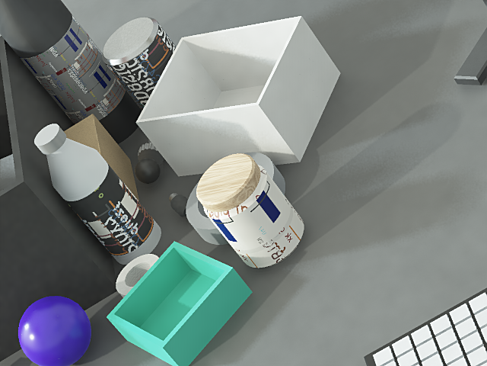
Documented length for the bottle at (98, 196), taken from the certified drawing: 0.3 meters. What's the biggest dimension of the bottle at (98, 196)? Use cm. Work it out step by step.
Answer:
Actual size ≈ 30.0 cm (from the question)
So the length is 30.0 cm.
